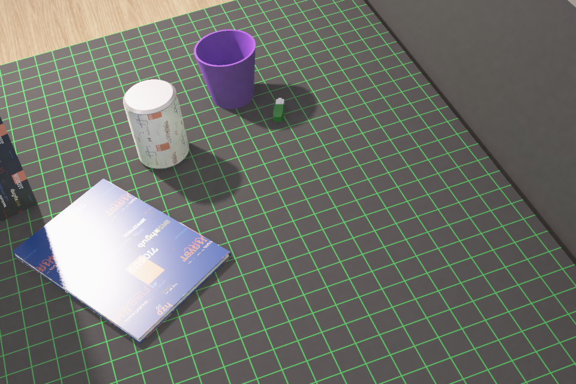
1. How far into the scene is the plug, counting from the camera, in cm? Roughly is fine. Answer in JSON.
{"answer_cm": 129}
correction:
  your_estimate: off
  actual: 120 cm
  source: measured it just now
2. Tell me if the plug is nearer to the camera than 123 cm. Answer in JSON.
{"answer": true}
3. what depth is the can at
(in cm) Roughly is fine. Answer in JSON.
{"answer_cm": 110}
